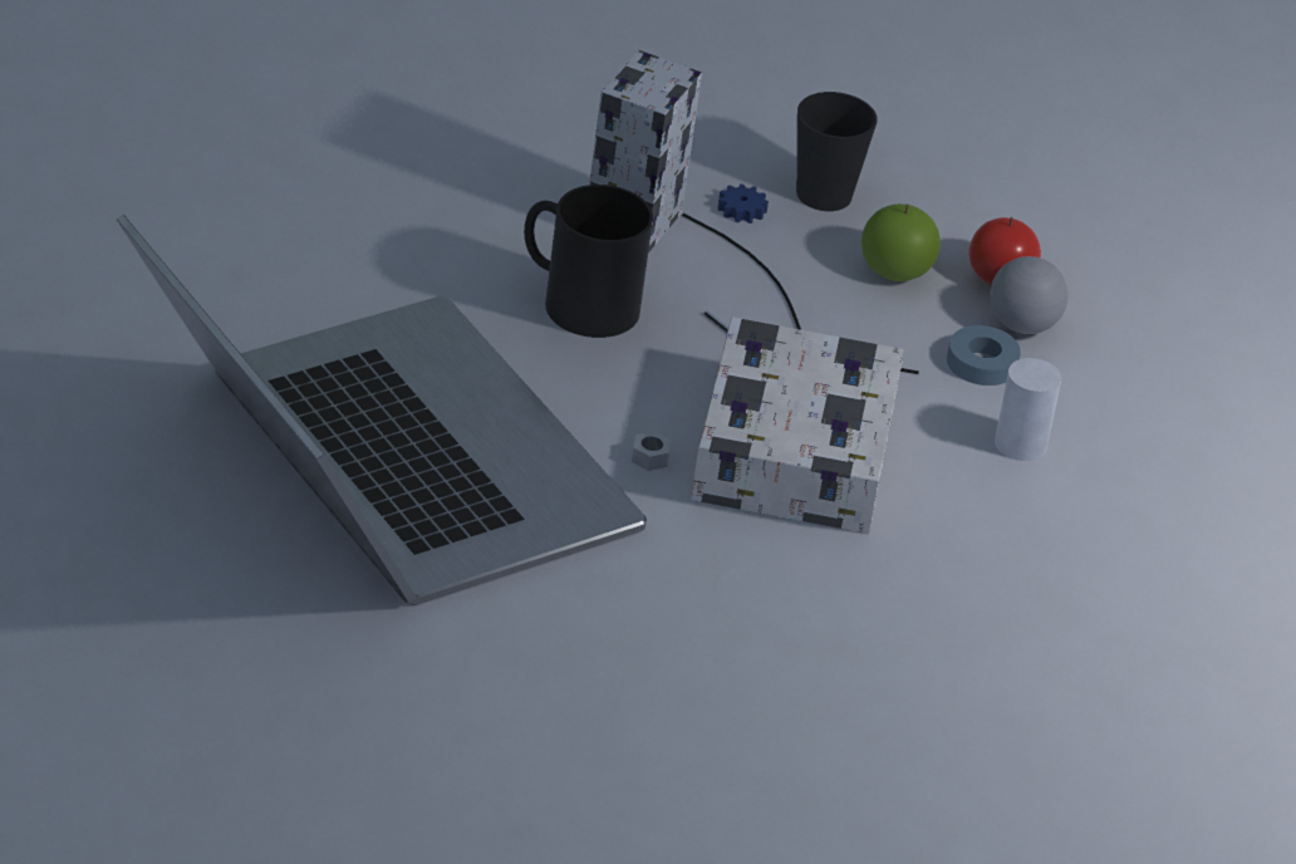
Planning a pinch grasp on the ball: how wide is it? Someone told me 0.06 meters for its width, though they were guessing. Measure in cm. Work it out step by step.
Distance from the camera ≈ 418.7 cm
Edge pixels: (991, 295), (1066, 295)
Size in pixels = 1066 − 991 = 75 px
Focal length ≈ 4460 px
Real size = distance from the camera × size in pixels / focal length = 418.7 × 75 / 4460 = 7.0 cm
